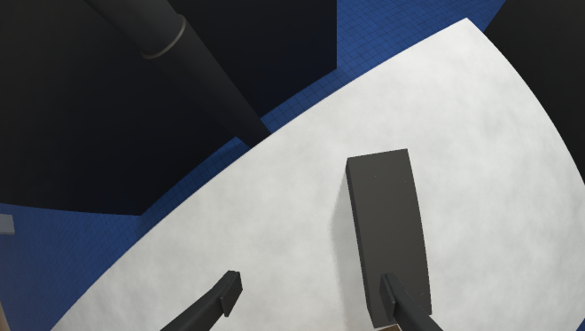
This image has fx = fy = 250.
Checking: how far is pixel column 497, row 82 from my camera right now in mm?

237 mm

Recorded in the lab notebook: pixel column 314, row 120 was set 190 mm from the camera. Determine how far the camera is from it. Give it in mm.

190 mm

